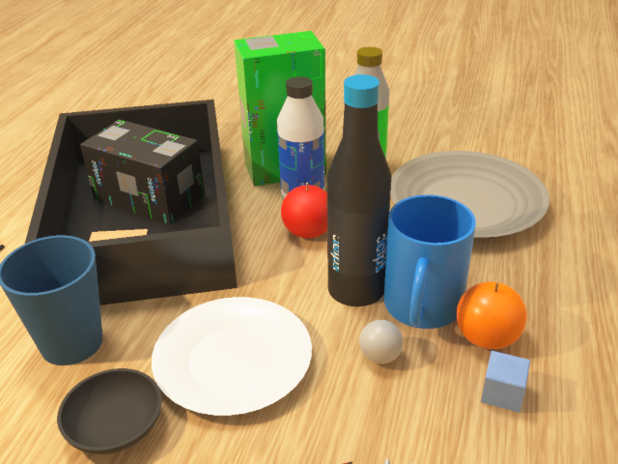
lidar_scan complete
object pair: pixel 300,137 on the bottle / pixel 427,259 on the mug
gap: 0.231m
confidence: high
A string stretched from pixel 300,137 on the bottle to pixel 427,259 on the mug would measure 0.231m.
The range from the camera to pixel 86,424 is 0.557m.
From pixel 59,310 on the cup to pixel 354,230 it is 0.258m.
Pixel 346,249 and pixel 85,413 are 0.261m apart.
